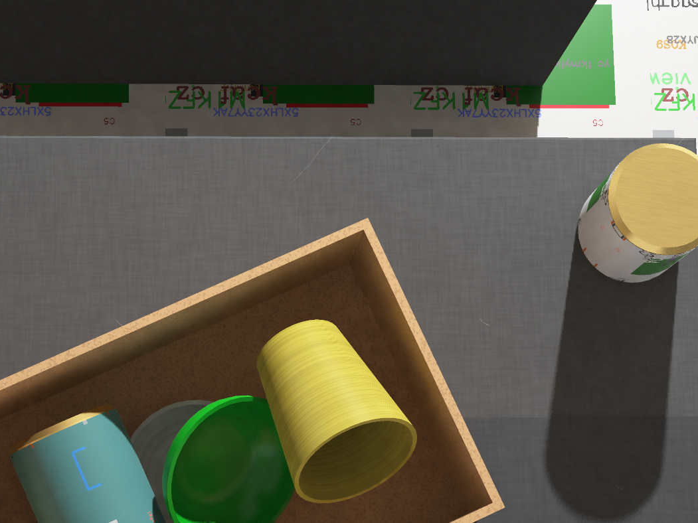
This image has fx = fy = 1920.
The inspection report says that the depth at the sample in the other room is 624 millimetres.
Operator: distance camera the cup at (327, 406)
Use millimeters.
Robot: 1162
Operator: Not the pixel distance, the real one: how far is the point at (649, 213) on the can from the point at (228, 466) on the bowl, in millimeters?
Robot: 319
